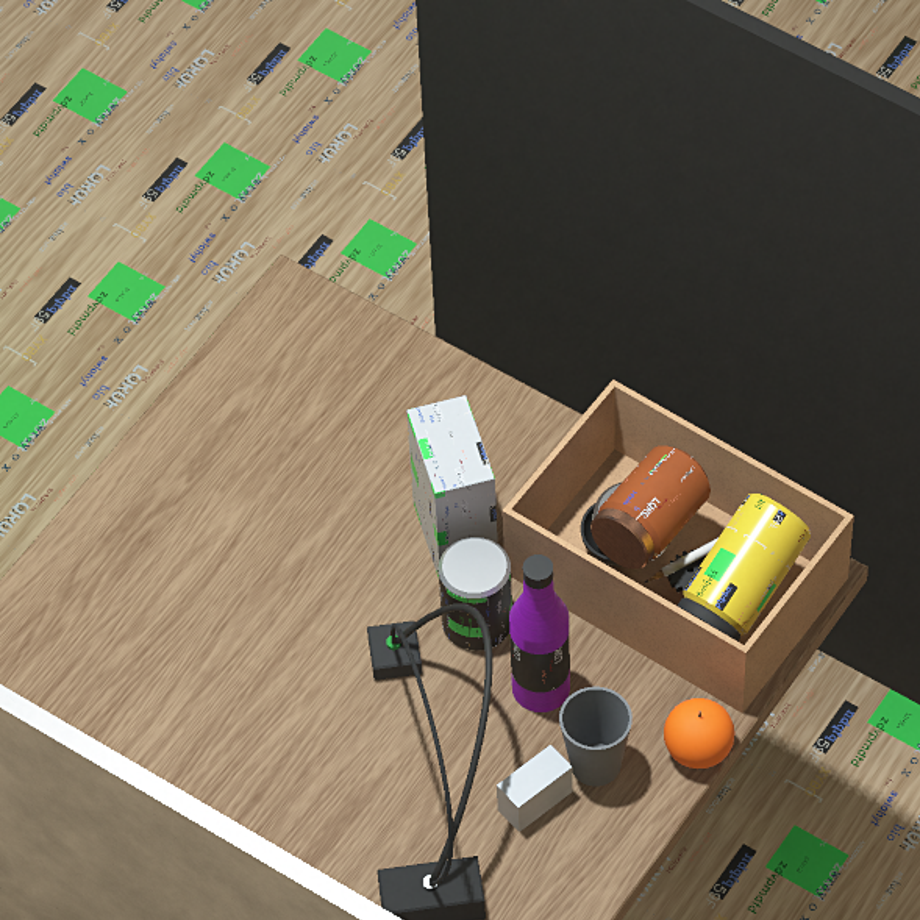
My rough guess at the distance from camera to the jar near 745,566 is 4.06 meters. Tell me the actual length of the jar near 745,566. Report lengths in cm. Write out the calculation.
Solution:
Depth ≈ 412.8 cm
Edges: (708, 622), (784, 508)
Apparent span = sqrt((784 - 708)^2 + (622 - 508)^2) = 137 px
Focal length ≈ 4080 px
True span = depth * apparent span / focal length = 412.8 * 137 / 4080 = 13.9 cm
